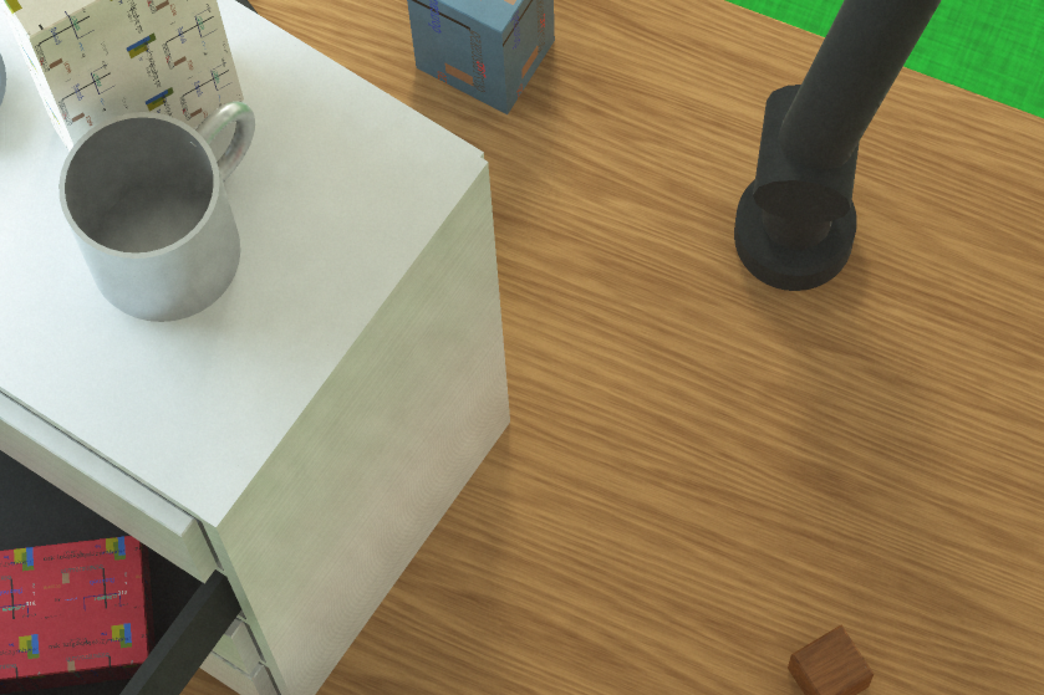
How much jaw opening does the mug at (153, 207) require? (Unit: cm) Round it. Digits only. 9
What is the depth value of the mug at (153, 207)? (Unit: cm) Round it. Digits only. 142
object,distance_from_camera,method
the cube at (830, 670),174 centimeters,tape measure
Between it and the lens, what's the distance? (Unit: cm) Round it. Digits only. 174
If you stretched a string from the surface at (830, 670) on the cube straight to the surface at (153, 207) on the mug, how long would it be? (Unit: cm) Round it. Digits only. 56
